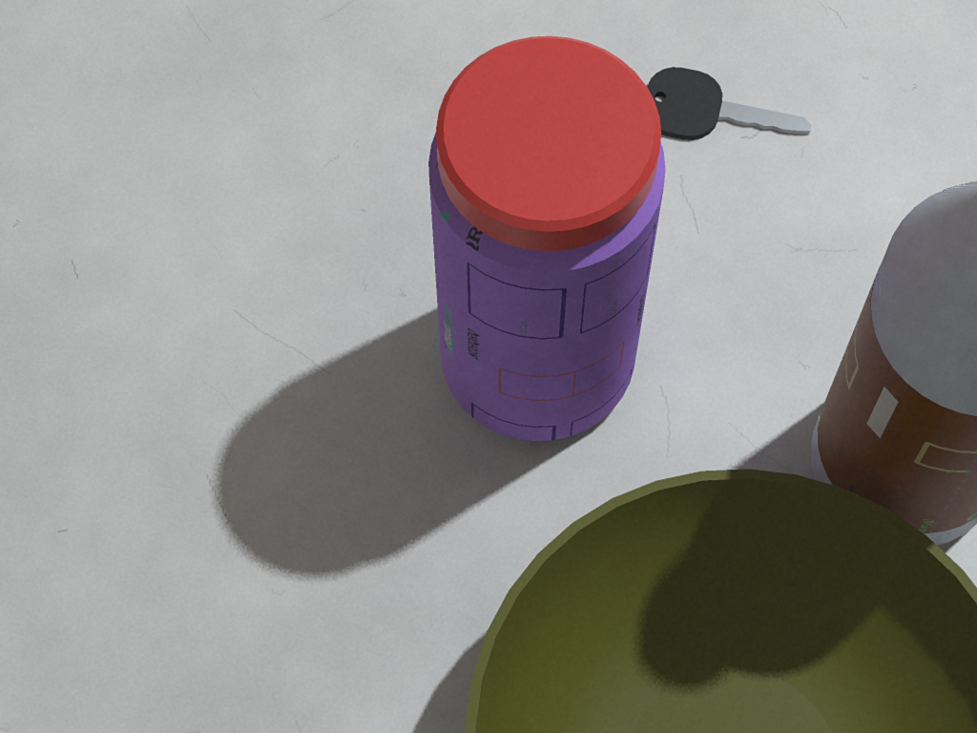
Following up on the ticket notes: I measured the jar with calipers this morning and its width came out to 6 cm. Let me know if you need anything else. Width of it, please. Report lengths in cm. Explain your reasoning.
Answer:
Actual size ≈ 6.0 cm (given)
So the width is 6.0 cm.
